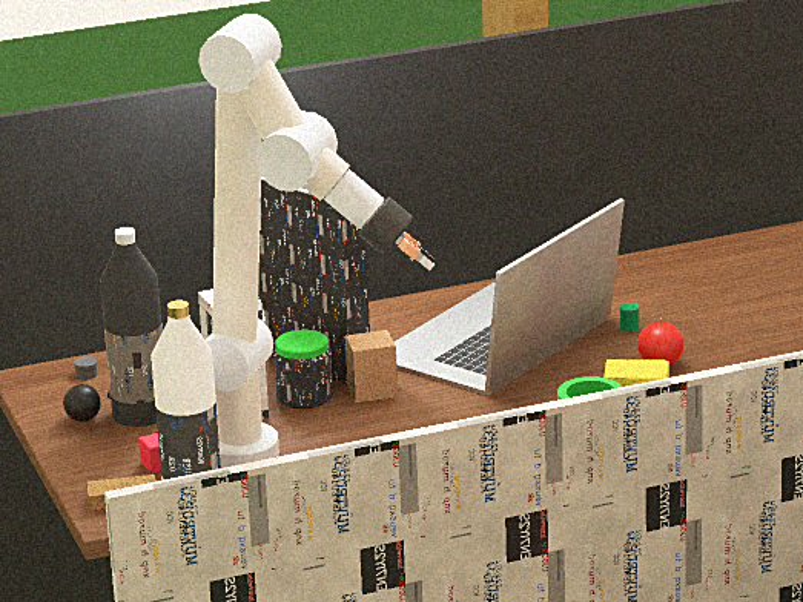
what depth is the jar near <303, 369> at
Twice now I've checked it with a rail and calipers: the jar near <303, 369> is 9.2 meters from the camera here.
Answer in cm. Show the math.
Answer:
Depth ≈ 920.0 cm (from the question)
No estimate is needed, so the answer is 920.0 cm.
